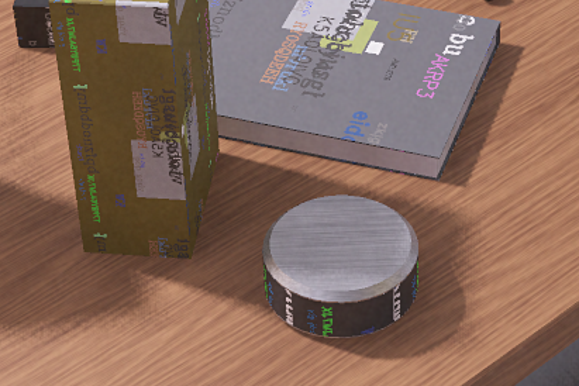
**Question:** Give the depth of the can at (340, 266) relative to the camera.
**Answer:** 97 cm.

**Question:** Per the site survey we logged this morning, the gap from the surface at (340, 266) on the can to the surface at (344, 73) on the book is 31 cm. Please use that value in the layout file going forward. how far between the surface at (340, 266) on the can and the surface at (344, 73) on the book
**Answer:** 31 cm.

